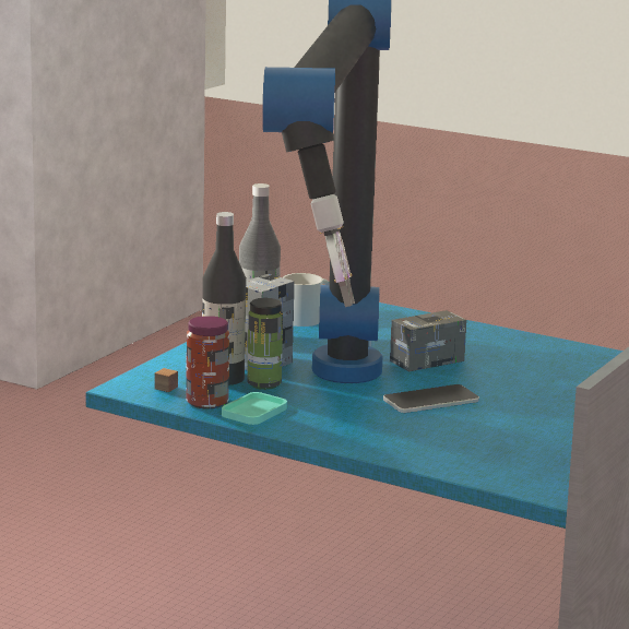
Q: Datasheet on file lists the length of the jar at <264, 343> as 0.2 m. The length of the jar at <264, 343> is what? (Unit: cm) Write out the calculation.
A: True size ≈ 20.0 cm, as given
So the length is 20.0 cm.
